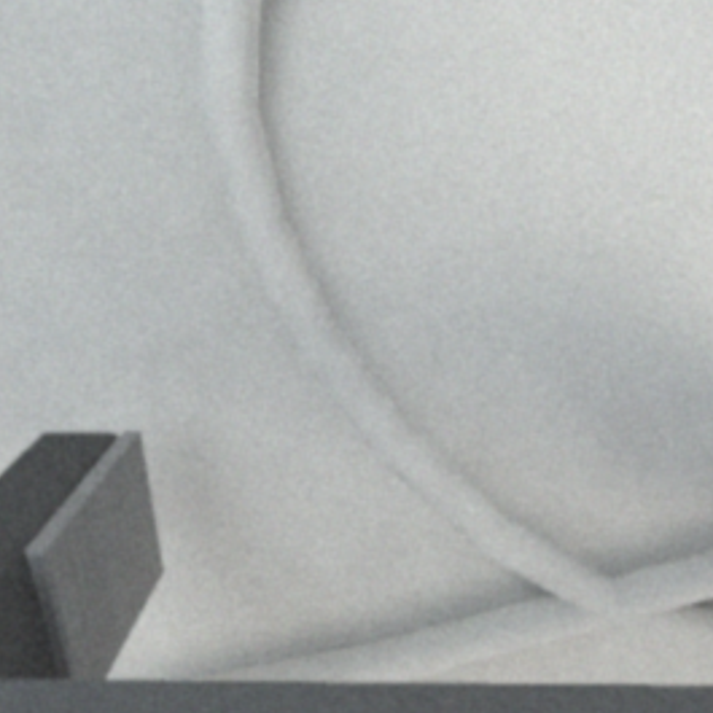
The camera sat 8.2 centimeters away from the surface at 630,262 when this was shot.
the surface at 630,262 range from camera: 8.2 centimeters.
